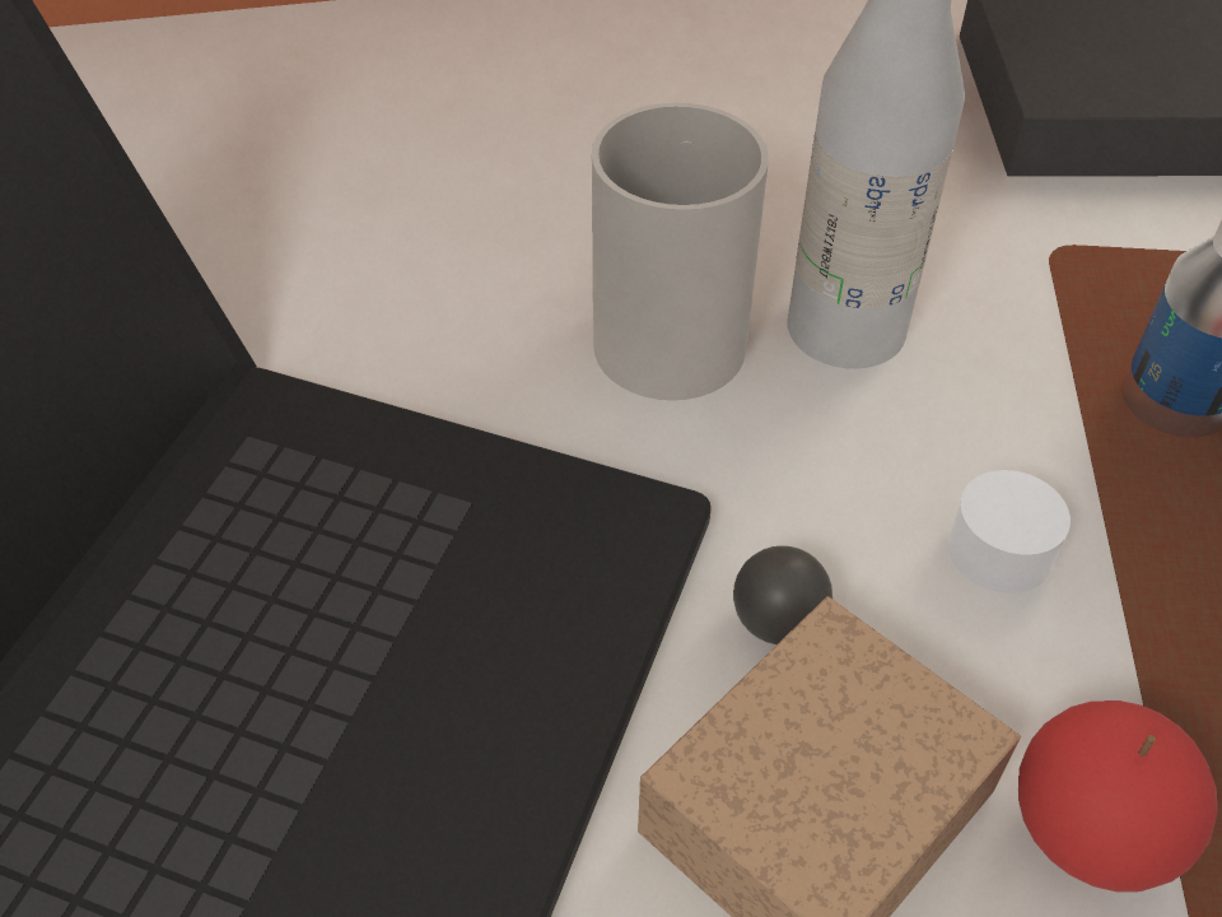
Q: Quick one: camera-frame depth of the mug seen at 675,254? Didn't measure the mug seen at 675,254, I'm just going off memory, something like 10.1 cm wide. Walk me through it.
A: True size ≈ 7.3 cm
Edge pixels: (592, 251), (756, 251)
Apparent size = 756 - 592 = 164 px
Focal length ≈ 1280 px
Depth = focal length × true size / apparent size = 1280 × 7.3 / 164 = 57.0 cm
